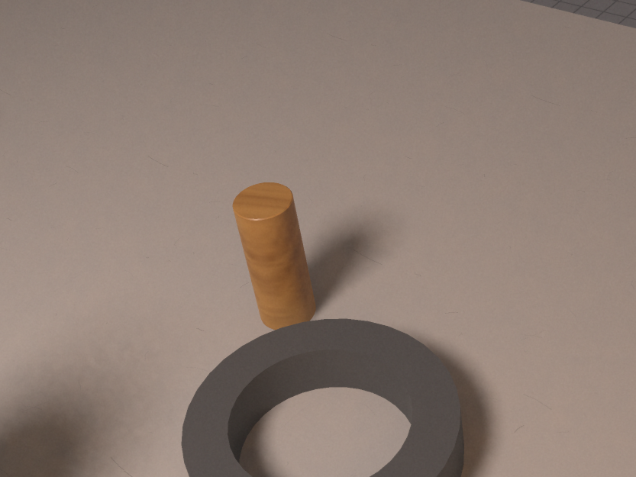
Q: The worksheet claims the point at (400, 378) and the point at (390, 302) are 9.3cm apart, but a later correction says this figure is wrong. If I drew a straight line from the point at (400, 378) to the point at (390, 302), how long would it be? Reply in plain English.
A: They're about 7.6cm apart.
